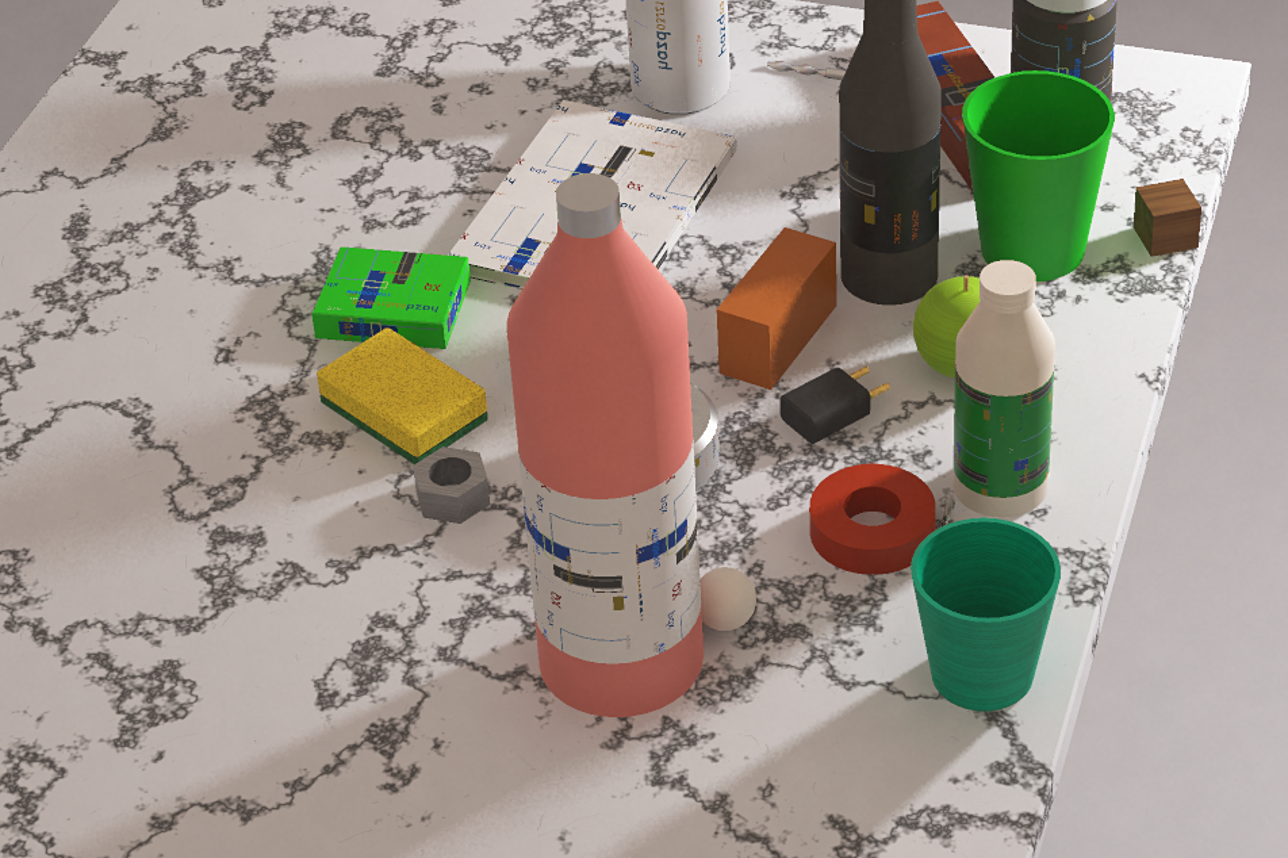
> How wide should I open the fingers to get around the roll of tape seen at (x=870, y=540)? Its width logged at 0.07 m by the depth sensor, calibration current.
0.07 m
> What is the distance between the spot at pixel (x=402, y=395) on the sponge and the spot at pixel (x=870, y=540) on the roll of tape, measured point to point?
0.3 m
